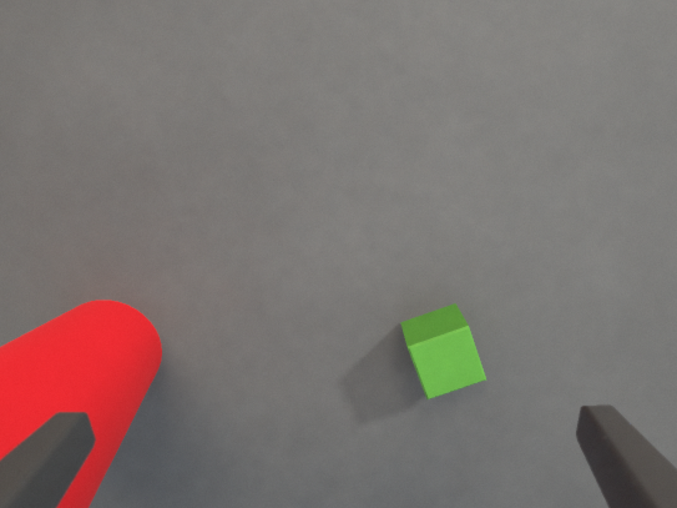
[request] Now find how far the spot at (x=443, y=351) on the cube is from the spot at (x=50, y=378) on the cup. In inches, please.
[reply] 5.4
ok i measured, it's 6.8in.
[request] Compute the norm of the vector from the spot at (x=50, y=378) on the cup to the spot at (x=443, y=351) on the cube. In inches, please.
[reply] 6.8
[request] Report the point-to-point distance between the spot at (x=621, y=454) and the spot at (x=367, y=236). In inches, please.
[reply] 6.9
